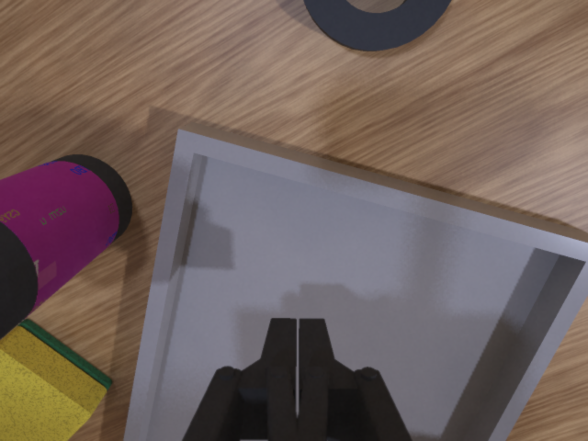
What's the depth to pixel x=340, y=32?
The depth is 0.164m.
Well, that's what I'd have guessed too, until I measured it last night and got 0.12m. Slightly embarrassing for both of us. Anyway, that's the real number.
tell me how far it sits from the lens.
It's 0.12m away.
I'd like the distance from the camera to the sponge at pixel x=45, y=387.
That's 0.16m.
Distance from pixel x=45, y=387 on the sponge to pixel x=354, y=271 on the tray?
0.116m
